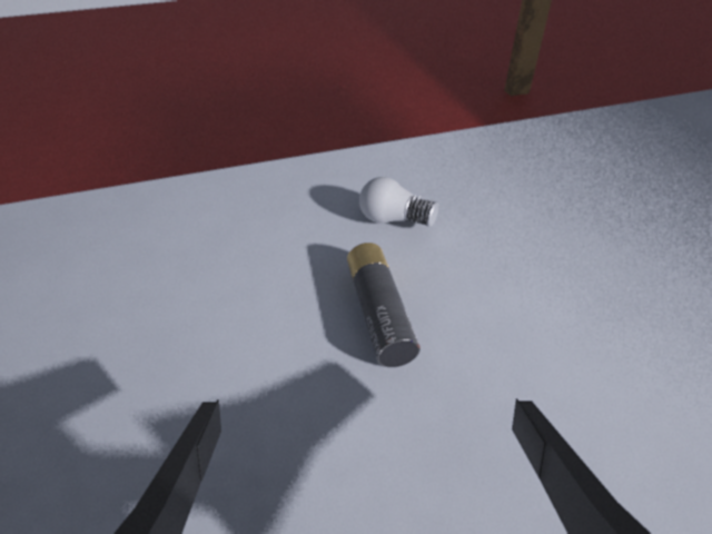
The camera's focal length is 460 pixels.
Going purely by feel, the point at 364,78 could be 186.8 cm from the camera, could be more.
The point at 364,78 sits 254.3 cm from the camera.
